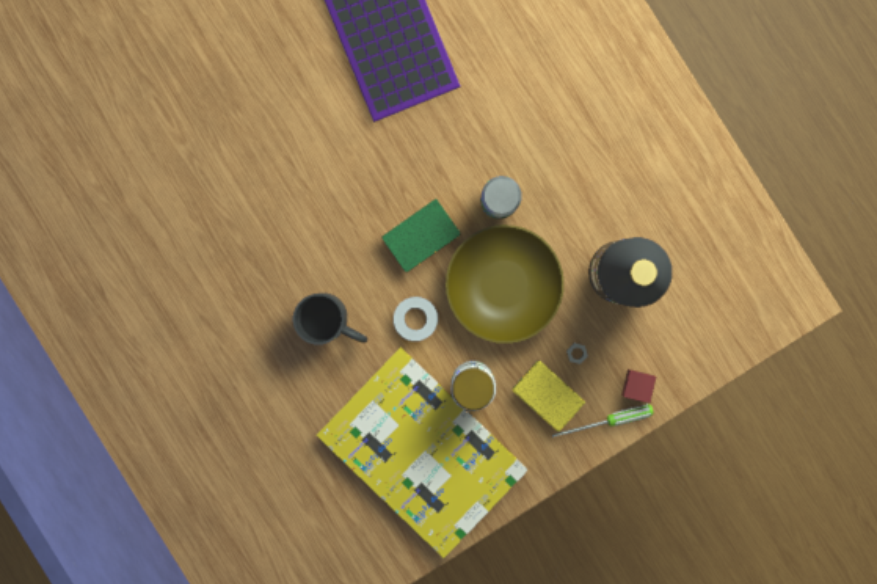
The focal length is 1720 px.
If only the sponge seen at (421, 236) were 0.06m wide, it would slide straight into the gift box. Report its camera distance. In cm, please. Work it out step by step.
Actual size ≈ 6.0 cm
Endpoints: (408, 217), (433, 253)
Size in pixels = √((433 − 408)² + (253 − 217)²) = 44 px
Depth = focal length × actual size ÷ size in pixels = 1720 × 6.0 ÷ 44 = 234.5 cm
